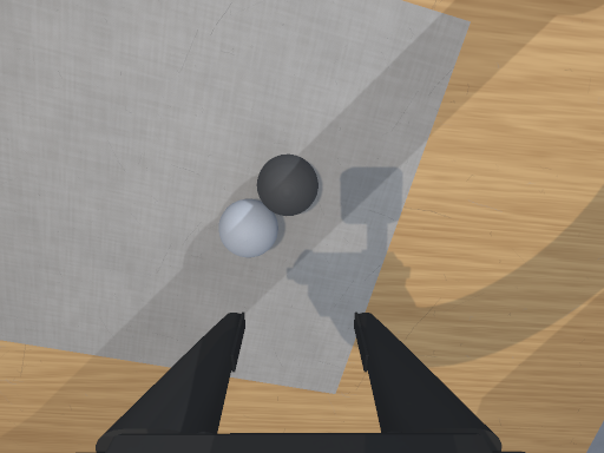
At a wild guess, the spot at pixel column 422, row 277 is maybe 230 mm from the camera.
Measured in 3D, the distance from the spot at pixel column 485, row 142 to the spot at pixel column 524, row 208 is 67 mm.
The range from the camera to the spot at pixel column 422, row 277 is 286 mm.
